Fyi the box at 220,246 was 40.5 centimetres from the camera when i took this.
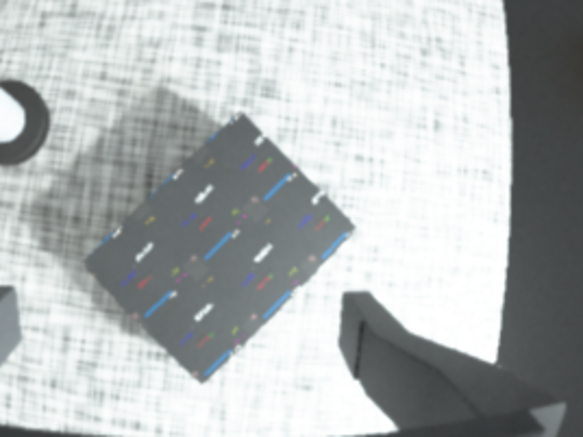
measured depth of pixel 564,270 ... 127 centimetres
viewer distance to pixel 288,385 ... 48.9 centimetres
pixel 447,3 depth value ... 55.7 centimetres
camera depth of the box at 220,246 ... 40.5 centimetres
